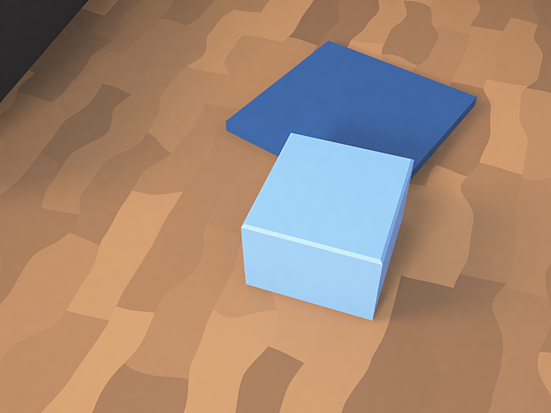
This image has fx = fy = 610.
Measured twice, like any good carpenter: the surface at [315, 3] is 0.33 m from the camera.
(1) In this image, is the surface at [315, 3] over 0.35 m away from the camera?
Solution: no
